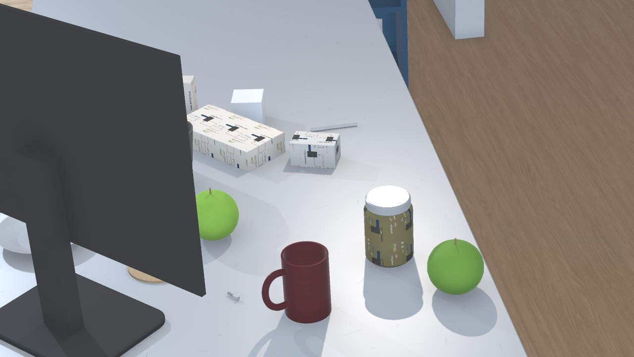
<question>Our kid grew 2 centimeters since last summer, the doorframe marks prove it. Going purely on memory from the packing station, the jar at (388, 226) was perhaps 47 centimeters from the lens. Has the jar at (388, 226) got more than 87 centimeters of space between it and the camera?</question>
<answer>Yes</answer>
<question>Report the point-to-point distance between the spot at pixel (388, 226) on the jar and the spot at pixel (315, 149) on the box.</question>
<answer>34 centimeters</answer>
